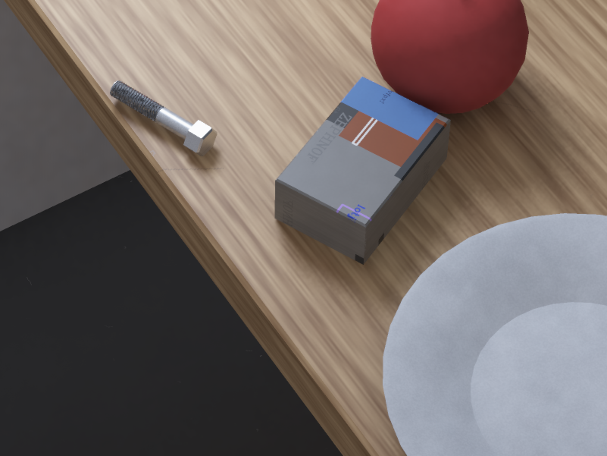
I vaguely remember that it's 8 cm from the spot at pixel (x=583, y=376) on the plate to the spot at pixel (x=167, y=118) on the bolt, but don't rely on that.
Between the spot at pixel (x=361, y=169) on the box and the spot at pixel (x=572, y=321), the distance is 11 cm.
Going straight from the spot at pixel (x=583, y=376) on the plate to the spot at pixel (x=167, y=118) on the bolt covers 21 cm.
